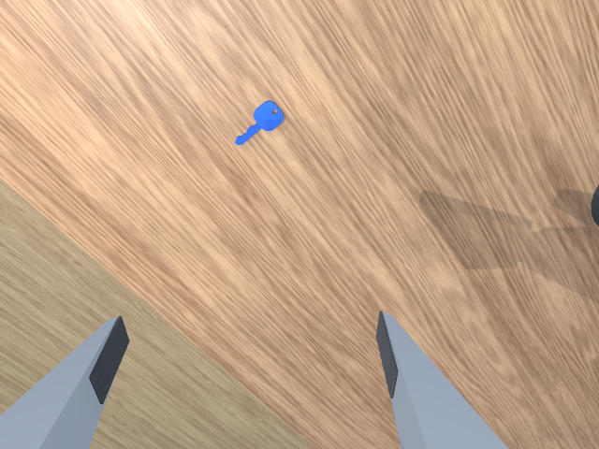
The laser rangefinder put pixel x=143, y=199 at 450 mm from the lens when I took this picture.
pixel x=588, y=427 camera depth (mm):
653
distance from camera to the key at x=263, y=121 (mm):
402
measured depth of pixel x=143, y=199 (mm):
450
